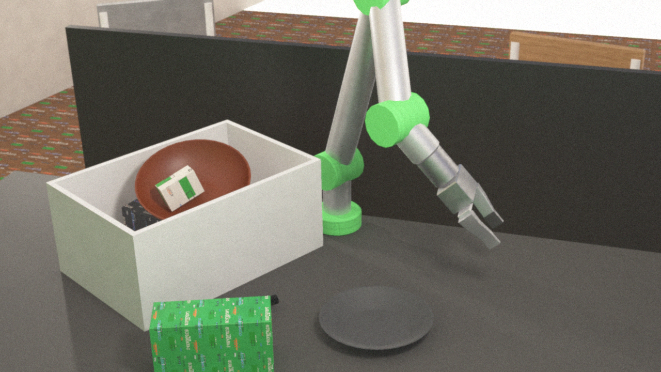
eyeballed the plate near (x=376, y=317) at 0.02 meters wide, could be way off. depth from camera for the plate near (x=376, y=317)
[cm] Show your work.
Real size: about 17.6 cm
Endpoints: (319, 317), (433, 317)
Size in the image = 433 - 319 = 114 px
Focal length: about 980 px
Distance = focal length * real size / size in the image = 980 * 17.6 / 114 = 151.3 cm
